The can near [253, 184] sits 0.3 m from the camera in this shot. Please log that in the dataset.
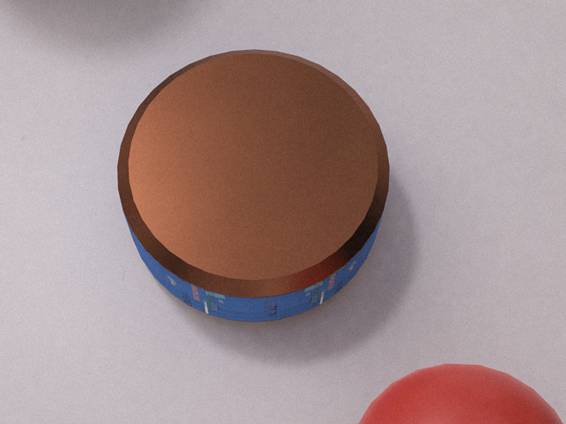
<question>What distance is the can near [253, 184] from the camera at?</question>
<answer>0.3 m</answer>
